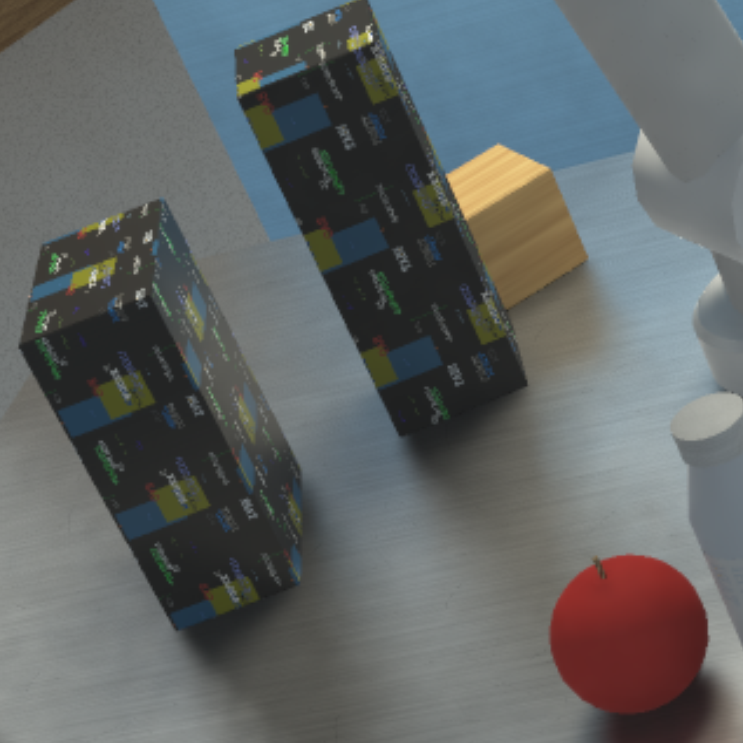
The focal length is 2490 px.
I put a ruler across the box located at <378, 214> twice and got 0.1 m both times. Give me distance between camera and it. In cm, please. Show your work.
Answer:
Real span ≈ 10.0 cm, as given
Edge pixels: (311, 247), (448, 186)
Span in pixels = √((448 - 311)² + (247 - 186)²) = 150 px
Depth = focal length × real span / span in pixels = 2490 × 10.0 / 150 = 166.0 cm
